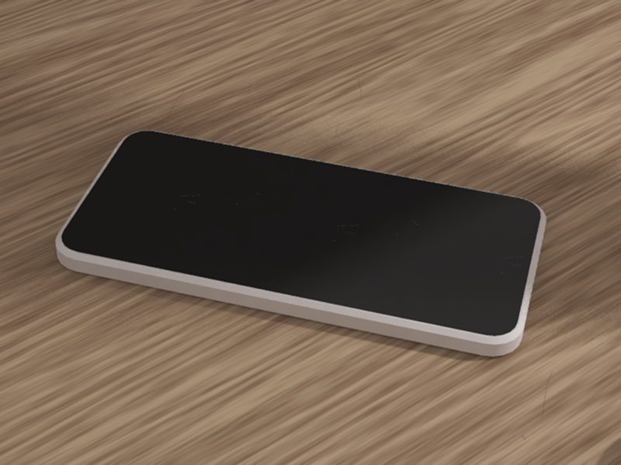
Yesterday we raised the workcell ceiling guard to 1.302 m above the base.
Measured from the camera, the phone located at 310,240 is 0.419 m away.
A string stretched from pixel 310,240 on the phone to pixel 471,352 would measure 0.065 m.
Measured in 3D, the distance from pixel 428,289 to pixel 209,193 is 0.084 m.
